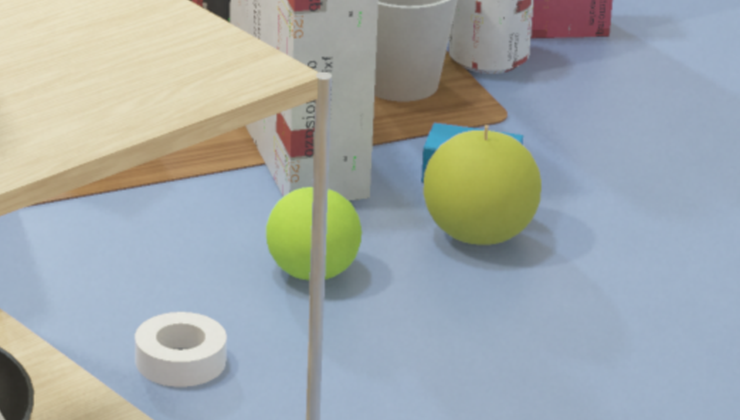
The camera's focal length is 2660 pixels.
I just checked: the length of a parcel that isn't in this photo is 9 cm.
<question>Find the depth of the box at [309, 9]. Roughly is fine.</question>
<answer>180 cm from the camera.</answer>
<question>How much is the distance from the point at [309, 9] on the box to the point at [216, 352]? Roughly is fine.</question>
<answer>26 cm</answer>
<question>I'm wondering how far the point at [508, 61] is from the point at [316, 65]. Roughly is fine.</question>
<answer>Roughly 28 cm.</answer>
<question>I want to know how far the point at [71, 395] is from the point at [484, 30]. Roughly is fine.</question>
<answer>It comes to 55 cm.</answer>
